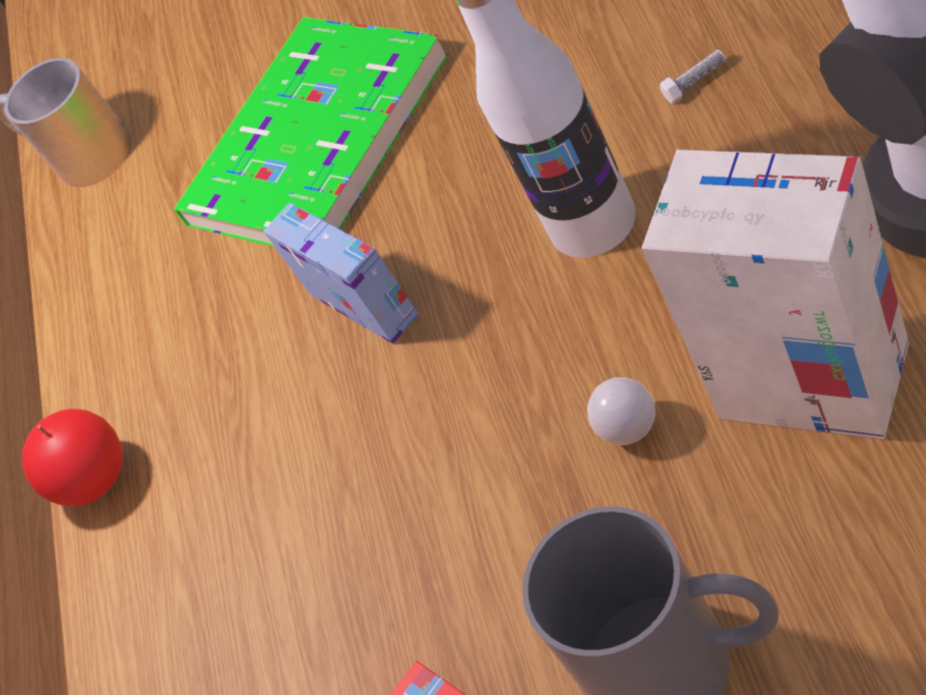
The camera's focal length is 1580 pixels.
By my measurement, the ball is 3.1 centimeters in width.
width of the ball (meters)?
0.031 meters
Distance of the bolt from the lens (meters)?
0.865 meters
